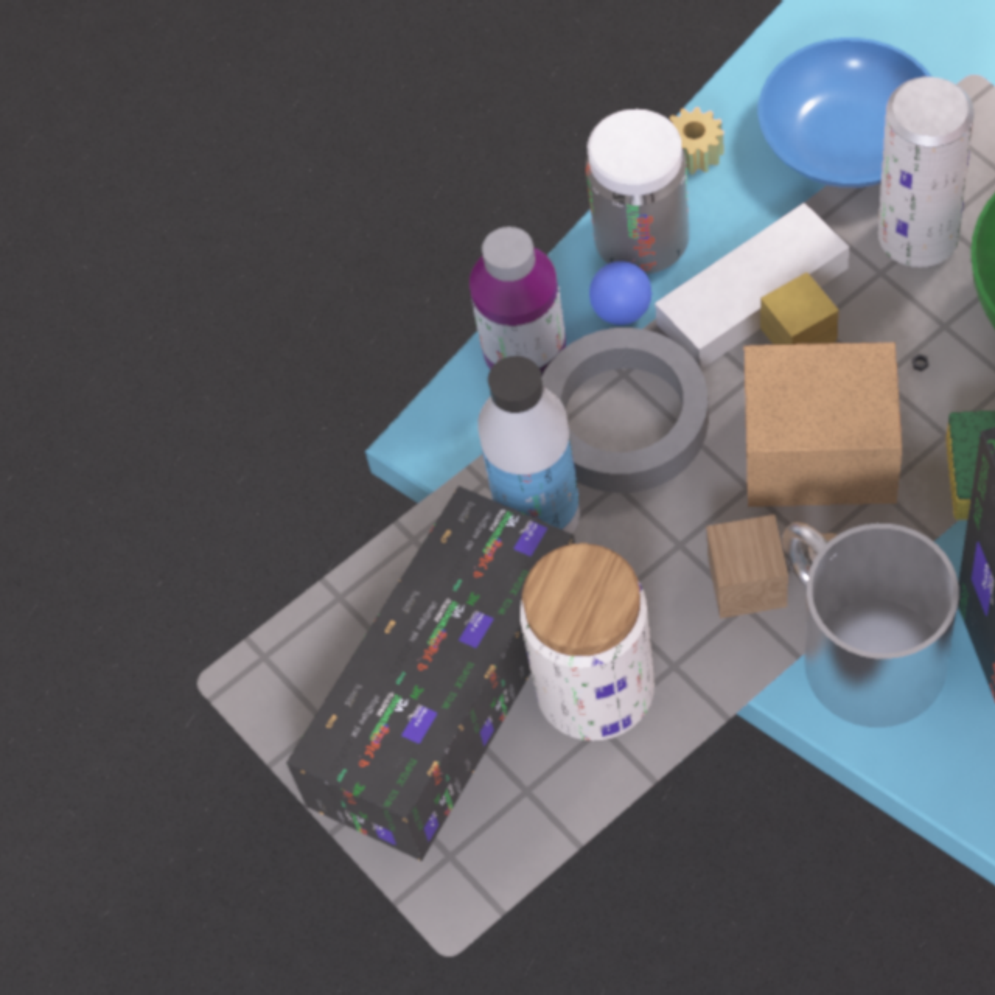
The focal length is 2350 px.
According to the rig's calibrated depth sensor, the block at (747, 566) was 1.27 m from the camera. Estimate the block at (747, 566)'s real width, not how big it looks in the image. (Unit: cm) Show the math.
Distance from the camera ~ 127.0 cm (as stated)
Opposite edges: (710, 572), (784, 560)
Size in pixels = sqrt((784 - 710)**2 + (572 - 560)**2) = 75 px
Physical size = distance from the camera * size in pixels / focal length = 127.0 * 75 / 2350 = 4.1 cm
